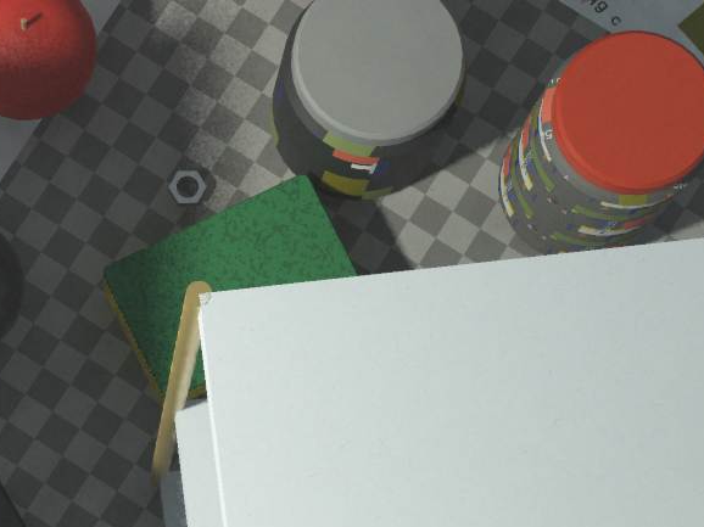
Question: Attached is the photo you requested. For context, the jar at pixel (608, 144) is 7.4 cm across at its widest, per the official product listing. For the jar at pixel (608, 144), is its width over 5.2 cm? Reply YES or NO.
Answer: YES

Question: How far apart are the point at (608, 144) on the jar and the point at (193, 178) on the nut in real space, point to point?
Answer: 22 cm

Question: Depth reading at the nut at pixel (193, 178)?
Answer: Depth: 122.1 cm.

